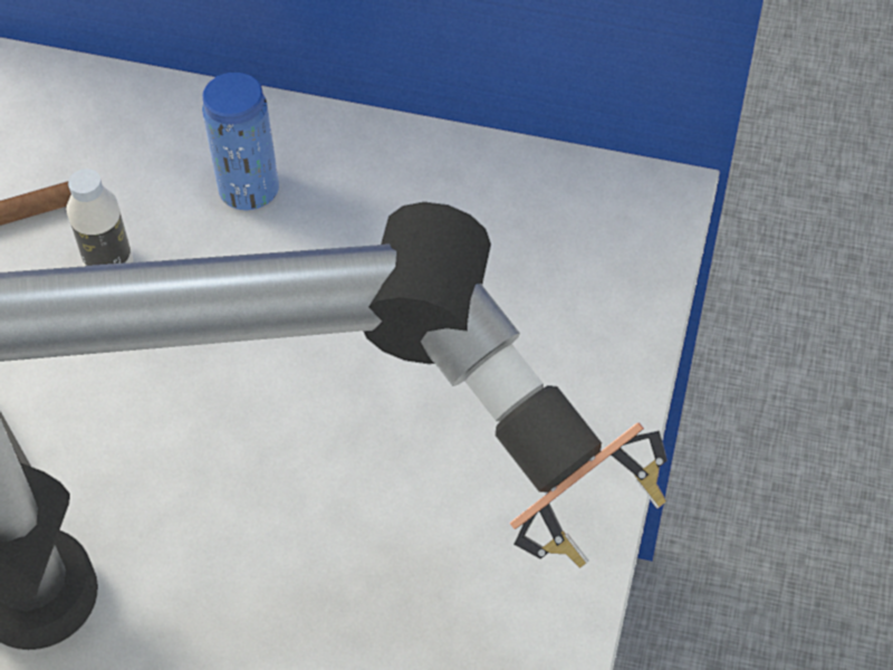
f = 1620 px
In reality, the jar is 0.2 feet wide.
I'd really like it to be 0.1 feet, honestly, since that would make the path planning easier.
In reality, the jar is 0.2 feet wide.
